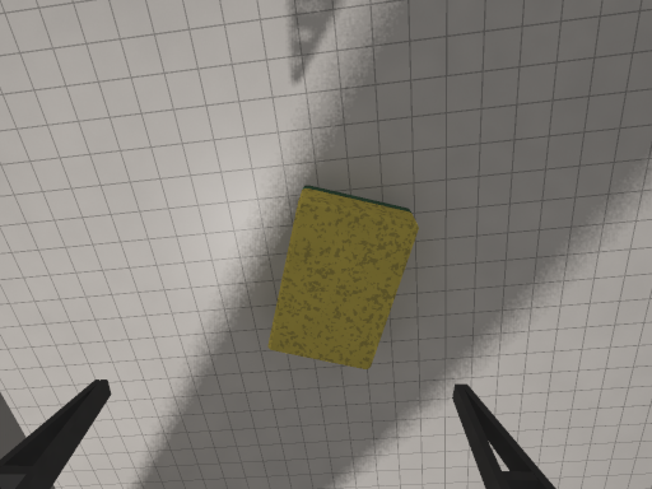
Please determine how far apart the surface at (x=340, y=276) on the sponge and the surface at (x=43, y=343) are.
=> 22 centimetres
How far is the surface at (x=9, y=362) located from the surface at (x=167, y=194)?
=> 18.5 centimetres
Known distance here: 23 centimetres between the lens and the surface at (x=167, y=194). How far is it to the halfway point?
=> 11.5 centimetres
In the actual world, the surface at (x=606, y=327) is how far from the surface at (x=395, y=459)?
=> 18 centimetres
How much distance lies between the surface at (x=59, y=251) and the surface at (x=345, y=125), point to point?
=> 19.3 centimetres
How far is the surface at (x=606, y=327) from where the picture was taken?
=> 25.6 centimetres
